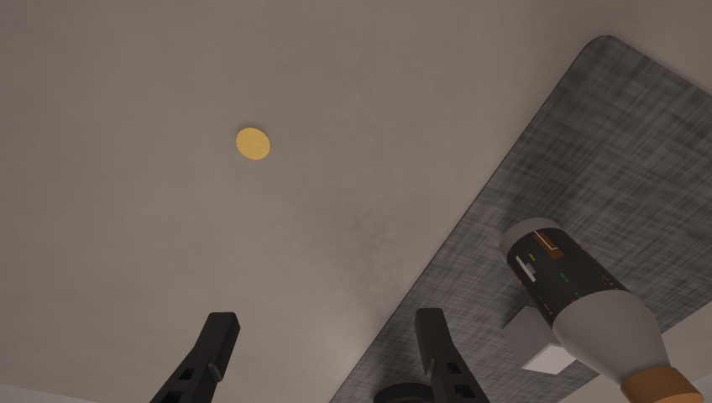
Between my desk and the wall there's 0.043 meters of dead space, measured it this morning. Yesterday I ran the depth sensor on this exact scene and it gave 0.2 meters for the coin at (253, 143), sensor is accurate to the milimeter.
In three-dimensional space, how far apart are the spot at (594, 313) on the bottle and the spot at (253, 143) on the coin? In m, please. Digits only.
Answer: 0.241
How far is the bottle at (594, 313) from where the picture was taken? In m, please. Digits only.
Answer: 0.173
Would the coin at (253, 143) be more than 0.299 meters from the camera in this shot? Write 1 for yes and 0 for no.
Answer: 0
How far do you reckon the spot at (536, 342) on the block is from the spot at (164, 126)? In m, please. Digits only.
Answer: 0.37
